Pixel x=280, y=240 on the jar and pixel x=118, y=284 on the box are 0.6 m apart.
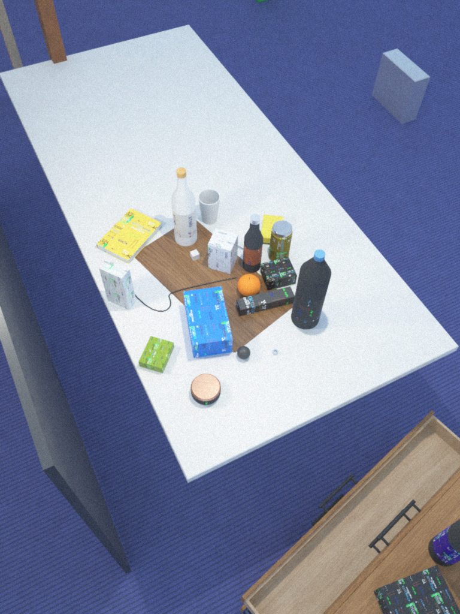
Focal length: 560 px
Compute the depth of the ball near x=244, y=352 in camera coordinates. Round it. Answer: Approximately 1.9 m
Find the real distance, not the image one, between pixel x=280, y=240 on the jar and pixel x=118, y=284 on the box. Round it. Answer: 0.6 m
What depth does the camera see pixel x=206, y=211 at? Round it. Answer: Approximately 2.2 m
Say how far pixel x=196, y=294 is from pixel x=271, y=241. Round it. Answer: Approximately 0.4 m
